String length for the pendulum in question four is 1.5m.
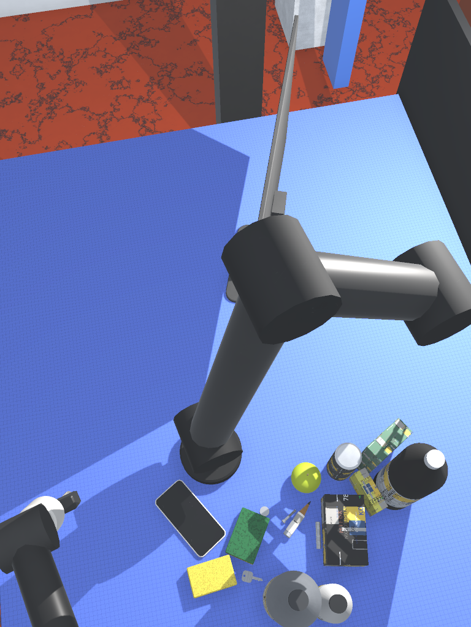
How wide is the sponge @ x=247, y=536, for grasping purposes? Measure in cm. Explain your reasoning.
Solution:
Depth ≈ 123.4 cm
Edge pixels: (233, 530), (261, 541)
Apparent span = √((261 - 233)² + (541 - 530)²) = 30 px
Focal length ≈ 610 px
Actual span = depth · apparent span / focal length = 123.4 · 30 / 610 = 6.1 cm
